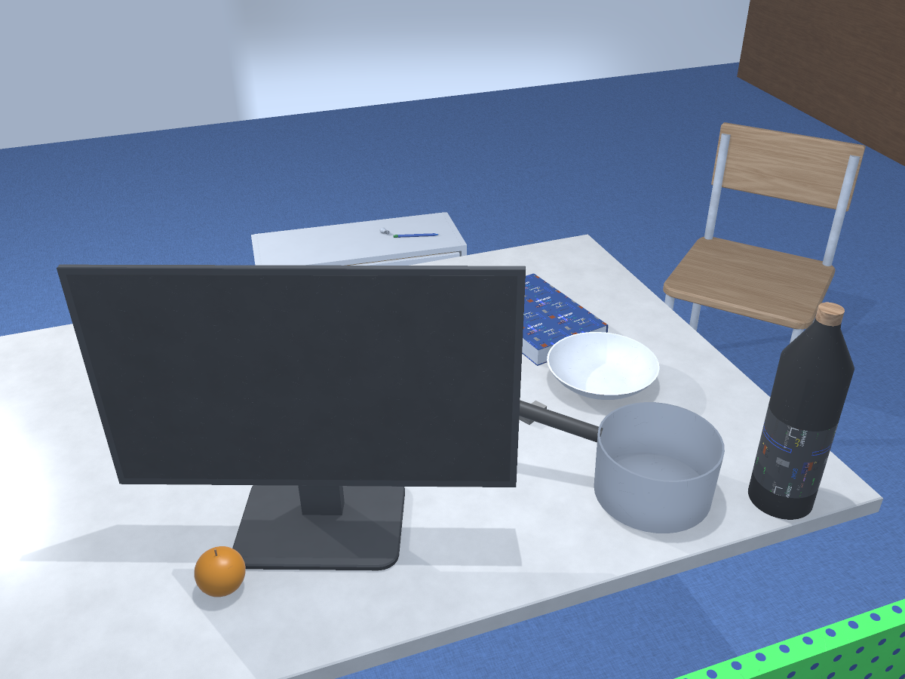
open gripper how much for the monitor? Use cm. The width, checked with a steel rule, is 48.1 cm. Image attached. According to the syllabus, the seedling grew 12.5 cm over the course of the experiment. 48.1 cm
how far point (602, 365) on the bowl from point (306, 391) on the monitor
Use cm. 56.4 cm
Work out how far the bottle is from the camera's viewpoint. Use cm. 99.4 cm
